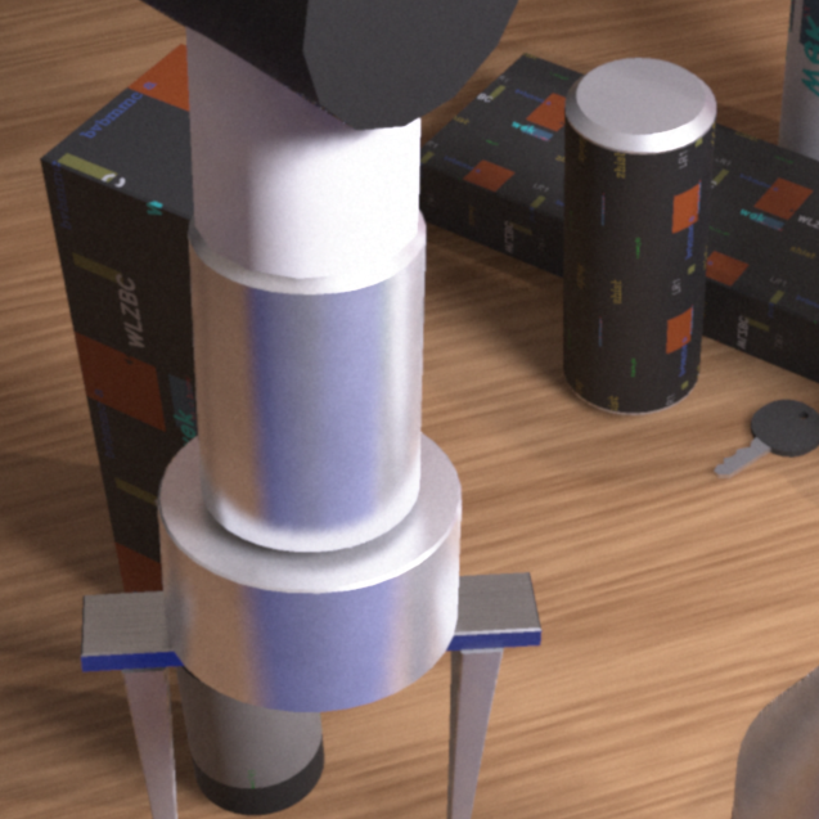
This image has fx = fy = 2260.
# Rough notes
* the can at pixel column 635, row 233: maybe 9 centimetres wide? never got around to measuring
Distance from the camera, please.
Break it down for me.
Actual span: about 5.2 cm
Opposite edges: (563, 235), (707, 237)
Span in the image = sqrt((707 - 563)^2 + (237 - 235)^2) = 144 px
Distance = focal length * actual span / span in the image = 2260 * 5.2 / 144 = 81.6 cm
